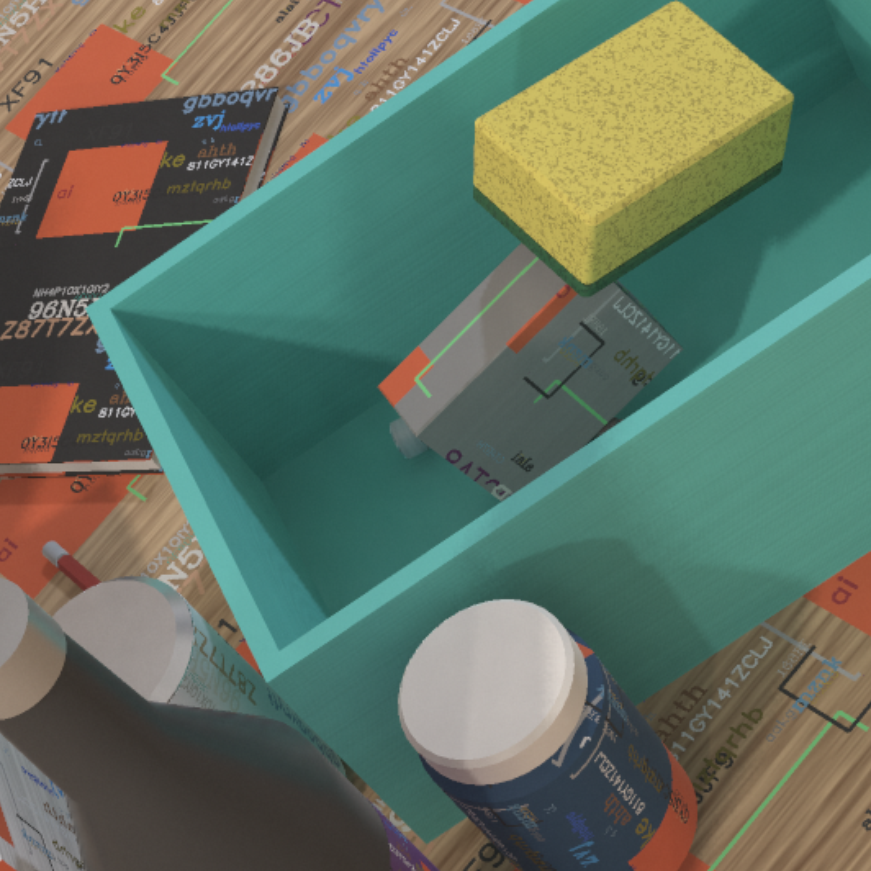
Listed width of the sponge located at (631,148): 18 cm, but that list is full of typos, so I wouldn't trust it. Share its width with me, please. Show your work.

Depth ~ 86.9 cm
Endpoints: (576, 59), (689, 232)
Size in pixels = sqrt((689 - 576)**2 + (232 - 59)**2) = 207 px
Focal length ~ 2540 px
Actual size = depth * size in pixels / focal length = 86.9 * 207 / 2540 = 7.1 cm
